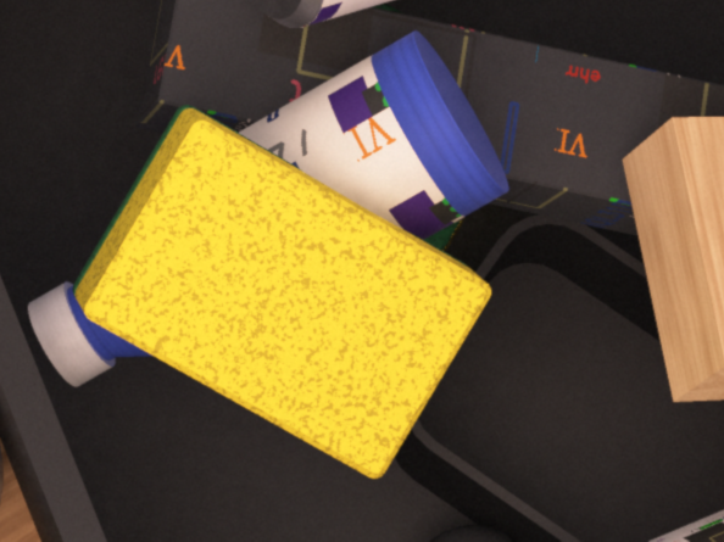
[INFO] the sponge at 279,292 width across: 6.8 centimetres
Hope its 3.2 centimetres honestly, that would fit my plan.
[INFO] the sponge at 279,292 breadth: 6.8 centimetres
